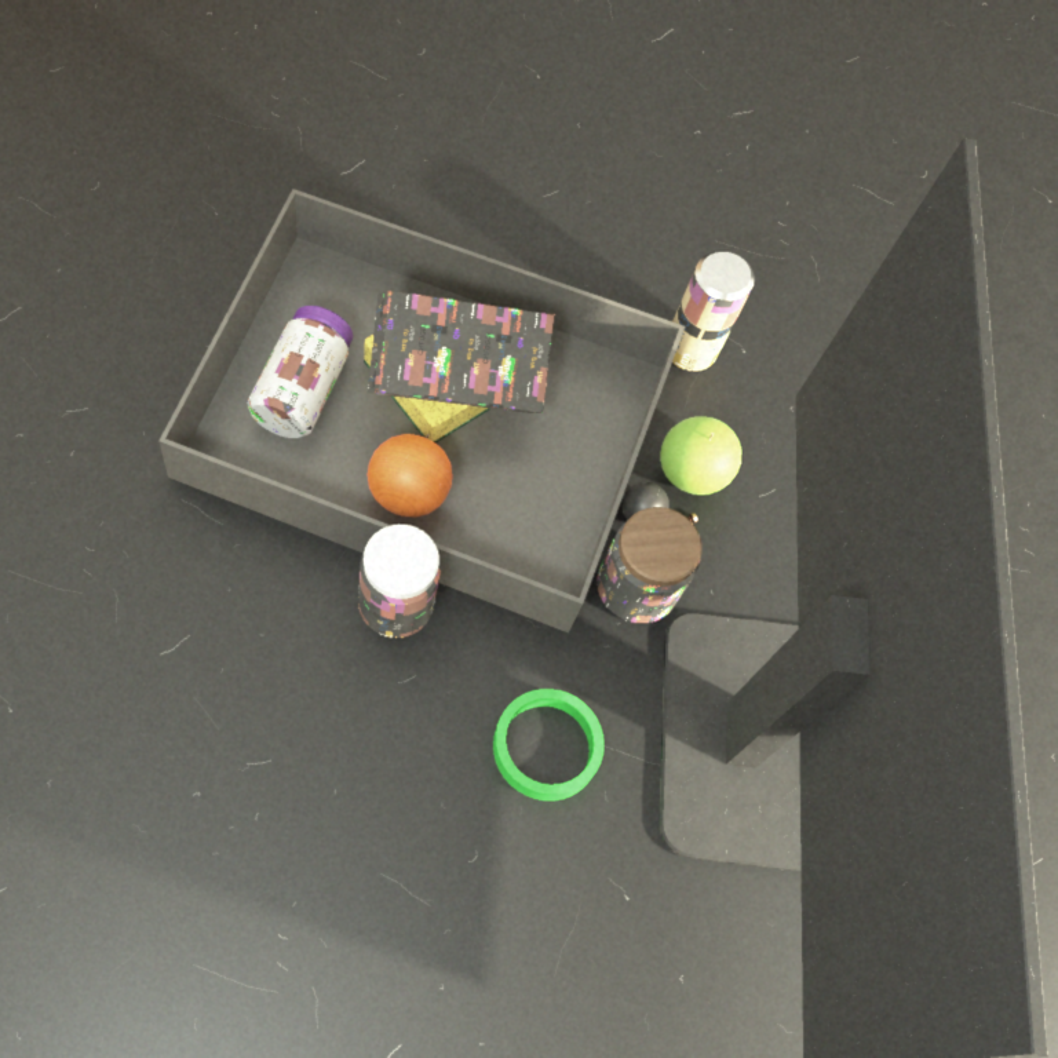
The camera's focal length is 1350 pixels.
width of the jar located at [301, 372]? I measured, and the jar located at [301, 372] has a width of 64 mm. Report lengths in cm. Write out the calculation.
Actual span ≈ 6.4 cm (as stated)
There's nothing to calculate: the width is 6.4 cm.
